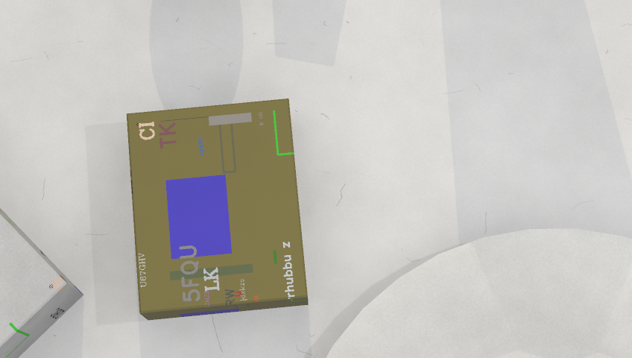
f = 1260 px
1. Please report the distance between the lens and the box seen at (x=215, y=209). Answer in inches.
roughly 21.2 inches
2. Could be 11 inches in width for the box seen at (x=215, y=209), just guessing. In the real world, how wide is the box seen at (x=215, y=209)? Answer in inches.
roughly 2.8 inches
